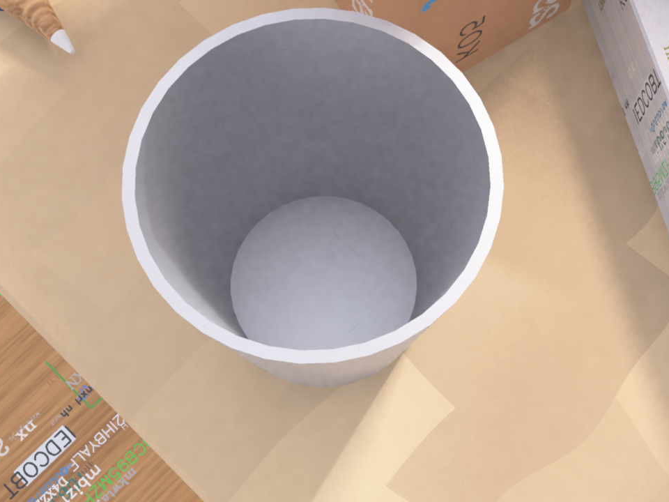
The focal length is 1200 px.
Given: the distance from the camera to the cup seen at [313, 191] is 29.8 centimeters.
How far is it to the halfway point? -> That would be 14.9 centimeters.
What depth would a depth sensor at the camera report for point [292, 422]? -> That's 28.6 centimeters.
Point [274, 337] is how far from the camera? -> The depth is 28.9 centimeters.
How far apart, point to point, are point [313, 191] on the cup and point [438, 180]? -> It comes to 4.7 centimeters.
